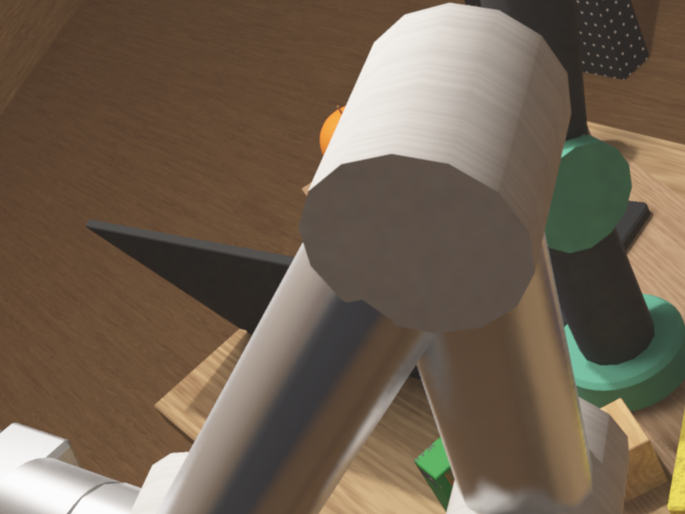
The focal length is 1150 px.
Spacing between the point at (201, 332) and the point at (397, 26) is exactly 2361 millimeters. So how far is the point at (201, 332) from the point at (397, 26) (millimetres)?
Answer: 2361
